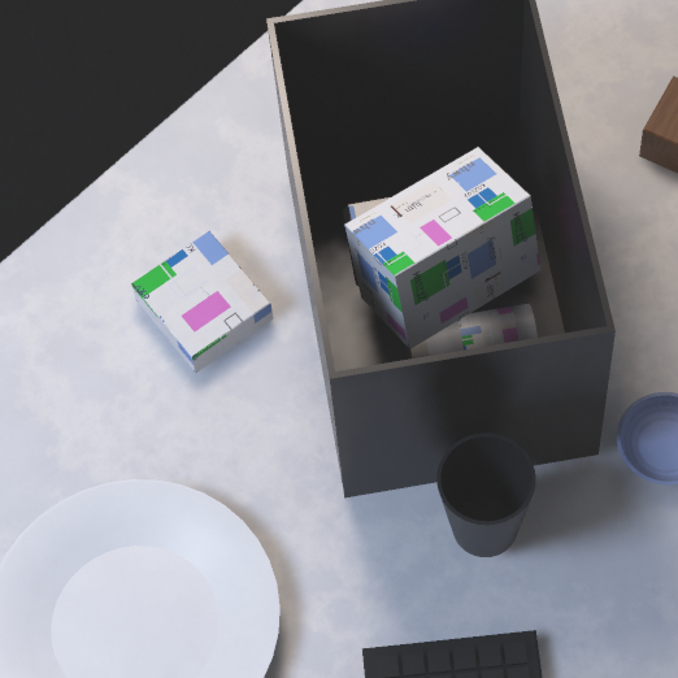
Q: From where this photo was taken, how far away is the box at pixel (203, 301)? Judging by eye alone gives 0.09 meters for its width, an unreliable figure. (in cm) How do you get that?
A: Physical size ~ 8.1 cm
Edge pixels: (163, 332), (242, 269)
Apparent size = sqrt((242 - 163)**2 + (332 - 269)**2) = 101 px
Focal length ~ 2270 px
Depth = focal length * physical size / apparent size = 2270 * 8.1 / 101 = 182.0 cm
